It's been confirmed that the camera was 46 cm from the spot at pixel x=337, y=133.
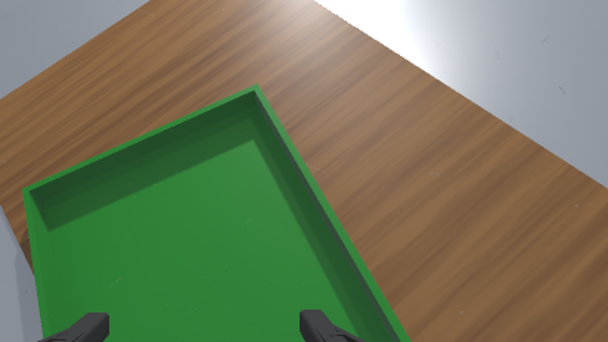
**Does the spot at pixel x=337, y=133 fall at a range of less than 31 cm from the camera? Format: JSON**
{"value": false}

